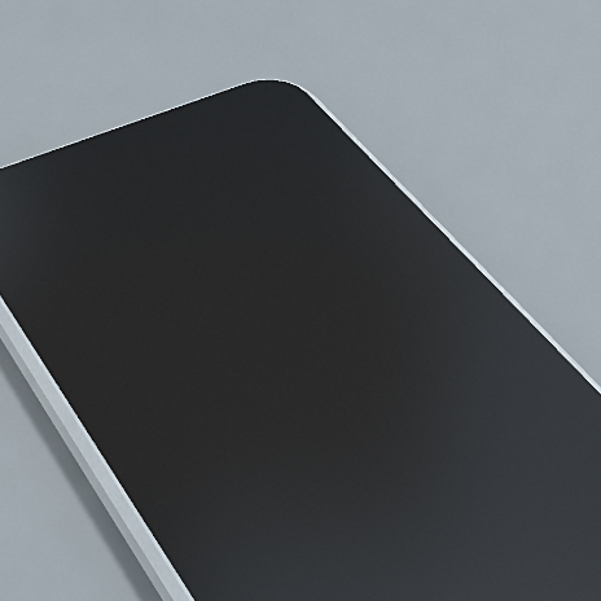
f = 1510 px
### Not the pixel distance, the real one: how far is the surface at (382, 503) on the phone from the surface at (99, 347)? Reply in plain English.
The distance from the surface at (382, 503) on the phone to the surface at (99, 347) is 5 cm.

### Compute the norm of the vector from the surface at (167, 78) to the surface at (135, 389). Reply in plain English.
The distance from the surface at (167, 78) to the surface at (135, 389) is 9 cm.

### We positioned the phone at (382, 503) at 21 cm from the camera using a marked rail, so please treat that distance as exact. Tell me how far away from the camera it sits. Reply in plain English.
The z-distance from the camera to the phone at (382, 503) is 21 cm.

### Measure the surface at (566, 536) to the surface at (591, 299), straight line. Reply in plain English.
Between the surface at (566, 536) and the surface at (591, 299), the distance is 6 cm.

